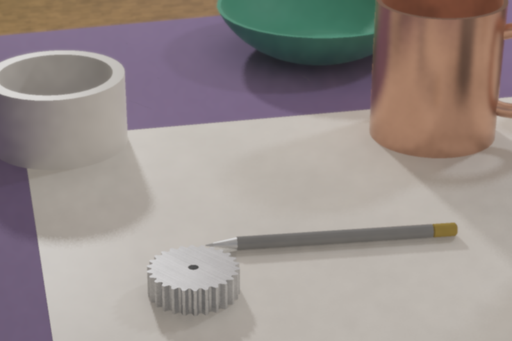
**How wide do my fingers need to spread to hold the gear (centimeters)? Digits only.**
5

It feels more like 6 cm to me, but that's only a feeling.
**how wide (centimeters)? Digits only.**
5

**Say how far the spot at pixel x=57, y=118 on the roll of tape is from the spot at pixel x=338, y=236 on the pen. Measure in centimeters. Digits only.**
20

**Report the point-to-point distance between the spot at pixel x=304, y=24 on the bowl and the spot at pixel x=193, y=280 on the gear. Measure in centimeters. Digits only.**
44

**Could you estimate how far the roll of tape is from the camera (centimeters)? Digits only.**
80

